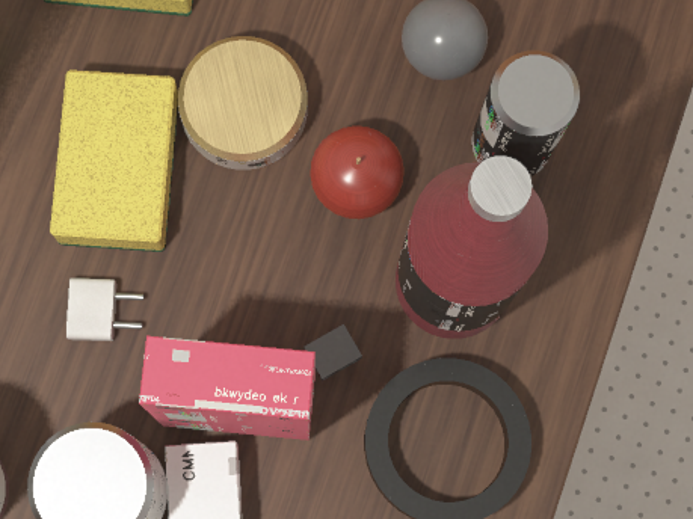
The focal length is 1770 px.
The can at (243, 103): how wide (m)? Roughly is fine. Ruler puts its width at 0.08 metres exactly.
The answer is 0.08 metres.

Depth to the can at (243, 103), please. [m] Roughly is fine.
It's 1.1 metres away.

